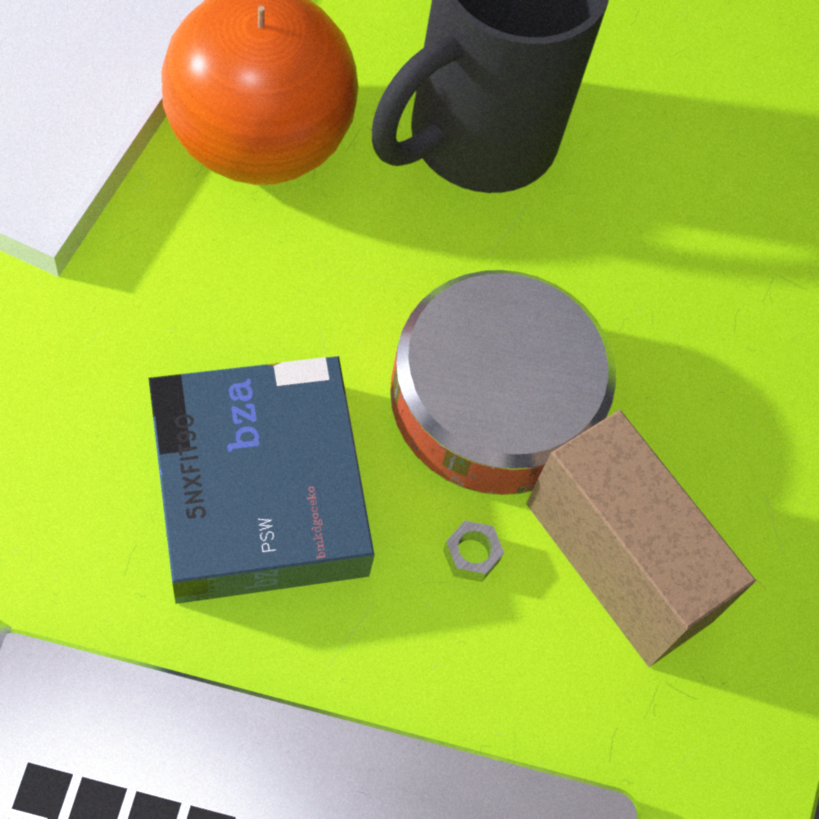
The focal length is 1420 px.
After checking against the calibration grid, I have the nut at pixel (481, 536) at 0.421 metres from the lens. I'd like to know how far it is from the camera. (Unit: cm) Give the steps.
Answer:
Depth = 42.1 cm (given)
No estimate is needed, so the answer is 42.1 cm.
